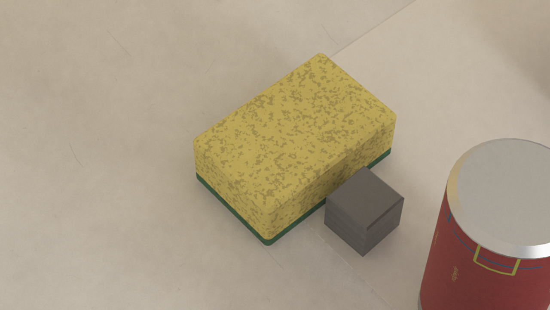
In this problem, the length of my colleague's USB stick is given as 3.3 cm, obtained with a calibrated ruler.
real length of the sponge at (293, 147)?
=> 10.9 cm end to end.
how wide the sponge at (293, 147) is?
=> Around 7.2 cm across.
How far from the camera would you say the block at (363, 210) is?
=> I'd say 57.7 cm.
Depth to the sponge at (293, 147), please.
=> 59.3 cm or so.
